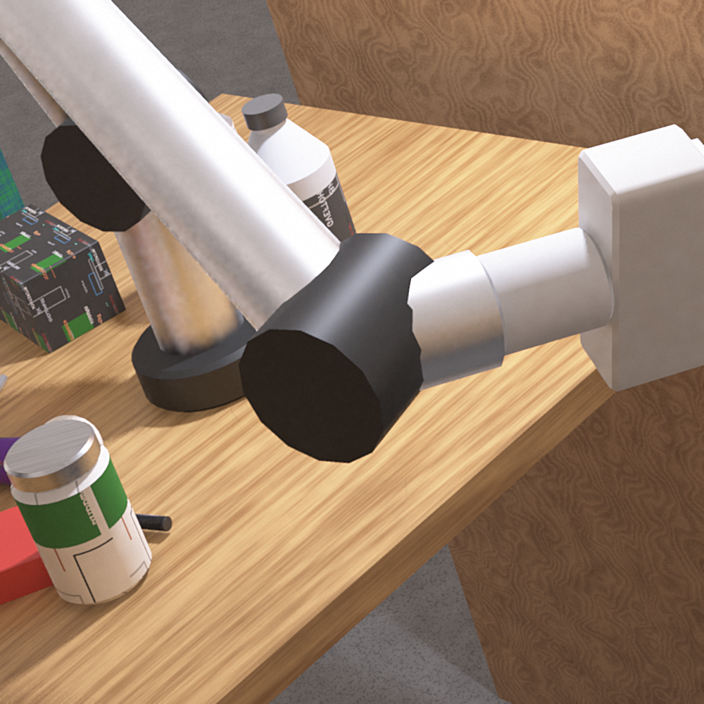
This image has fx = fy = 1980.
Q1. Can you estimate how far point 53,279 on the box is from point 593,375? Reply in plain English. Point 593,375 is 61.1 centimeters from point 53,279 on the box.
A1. From what you told me, 61.1 centimeters.

